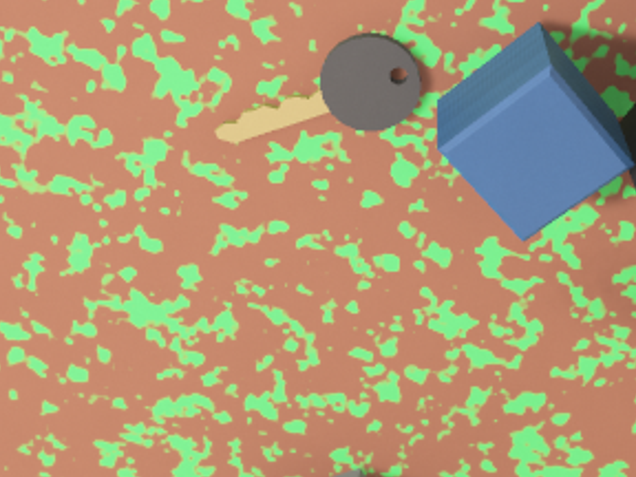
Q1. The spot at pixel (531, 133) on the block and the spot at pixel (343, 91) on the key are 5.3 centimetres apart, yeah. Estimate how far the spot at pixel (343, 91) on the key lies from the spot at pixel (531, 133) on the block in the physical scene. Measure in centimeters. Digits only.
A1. 5.3

